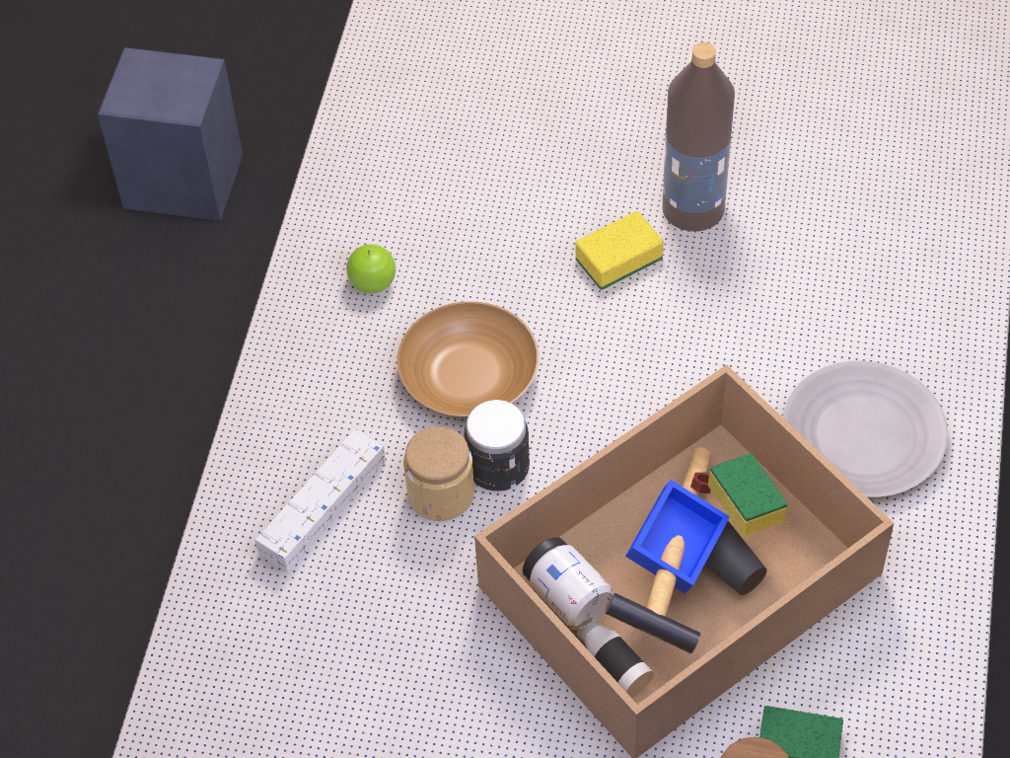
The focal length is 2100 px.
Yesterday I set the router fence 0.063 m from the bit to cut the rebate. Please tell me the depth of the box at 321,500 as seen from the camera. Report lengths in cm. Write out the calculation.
True size ≈ 5.7 cm
Edges: (304, 485), (338, 515)
Apparent size = sqrt((338 - 304)^2 + (515 - 485)^2) = 45 px
Distance from the camera = focal length * true size / apparent size = 2100 * 5.7 / 45 = 266.0 cm
